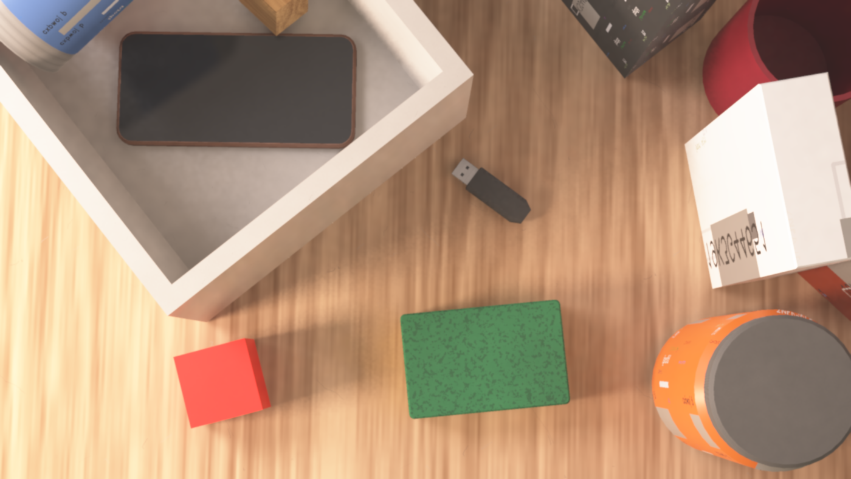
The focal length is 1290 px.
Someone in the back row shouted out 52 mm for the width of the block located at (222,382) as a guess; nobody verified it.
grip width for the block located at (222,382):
47 mm
